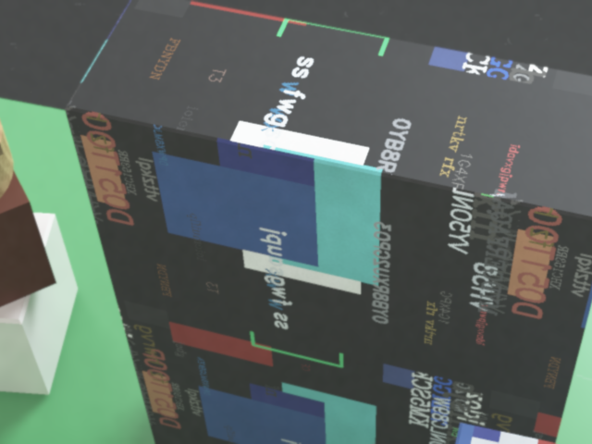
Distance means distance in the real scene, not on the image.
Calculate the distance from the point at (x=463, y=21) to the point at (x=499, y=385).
~49.7 inches
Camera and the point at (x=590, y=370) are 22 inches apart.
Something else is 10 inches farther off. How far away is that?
32 inches
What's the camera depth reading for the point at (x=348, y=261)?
~15.2 inches
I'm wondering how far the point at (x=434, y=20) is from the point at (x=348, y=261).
~50.6 inches
